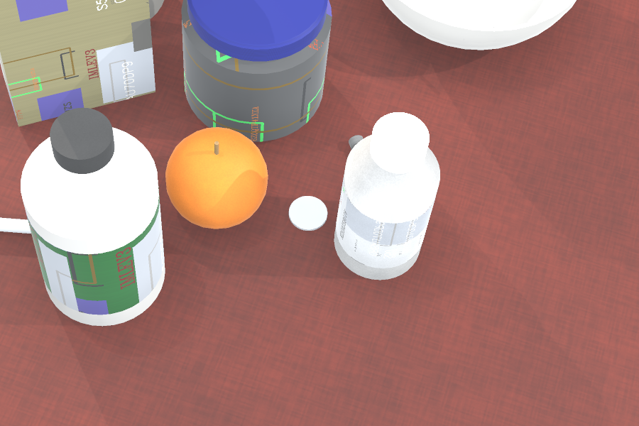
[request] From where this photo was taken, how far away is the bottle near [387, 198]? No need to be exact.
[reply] approx. 0.67 m
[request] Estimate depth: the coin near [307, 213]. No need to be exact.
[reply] approx. 0.76 m
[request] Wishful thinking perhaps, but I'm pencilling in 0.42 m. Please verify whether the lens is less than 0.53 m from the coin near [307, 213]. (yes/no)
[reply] no
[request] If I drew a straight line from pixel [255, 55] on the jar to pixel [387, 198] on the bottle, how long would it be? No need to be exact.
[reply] approx. 0.11 m
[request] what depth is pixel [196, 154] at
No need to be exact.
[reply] approx. 0.72 m
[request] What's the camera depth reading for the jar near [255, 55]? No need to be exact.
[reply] approx. 0.71 m
